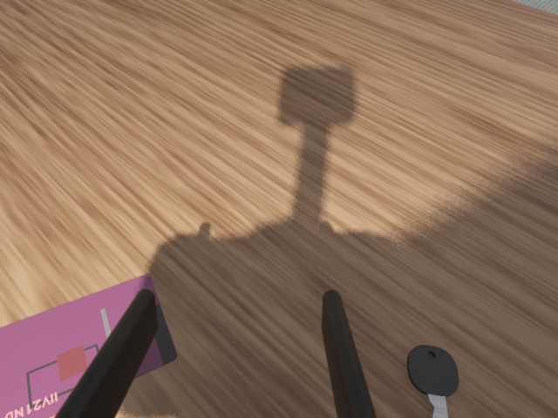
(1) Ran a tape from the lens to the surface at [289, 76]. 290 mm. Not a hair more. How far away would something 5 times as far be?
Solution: 1450 mm
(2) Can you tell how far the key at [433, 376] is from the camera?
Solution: roughly 146 mm
